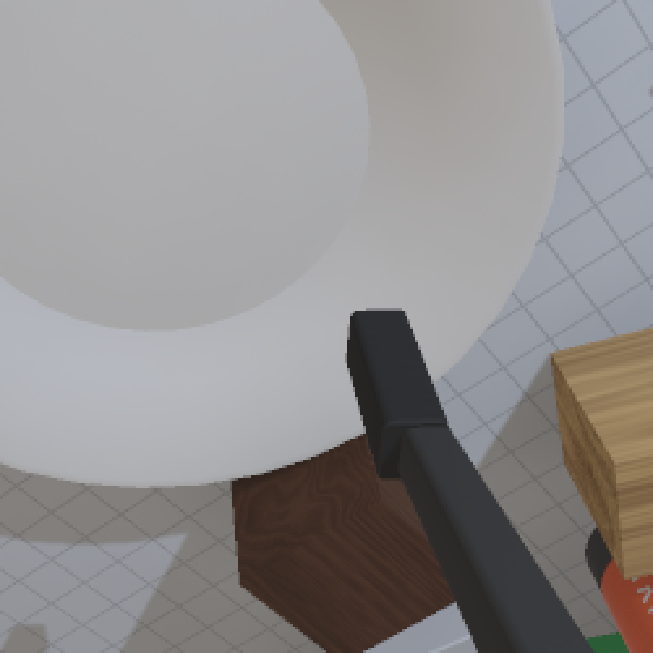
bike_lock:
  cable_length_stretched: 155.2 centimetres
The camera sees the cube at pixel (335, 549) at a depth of 27.1 centimetres.
